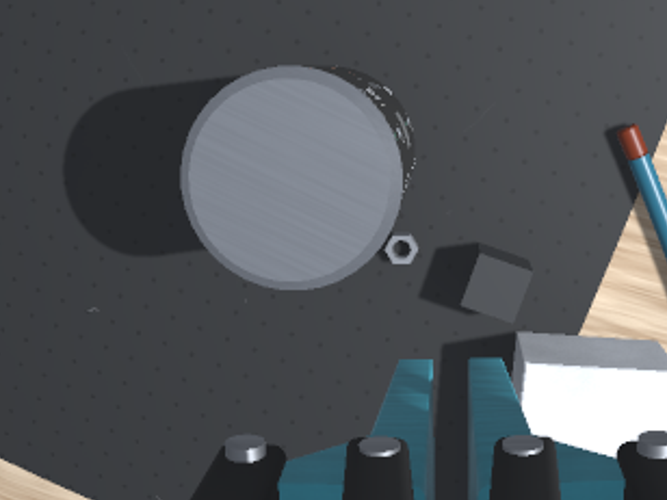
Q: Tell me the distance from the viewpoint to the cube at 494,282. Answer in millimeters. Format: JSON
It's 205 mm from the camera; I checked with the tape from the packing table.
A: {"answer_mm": 205}
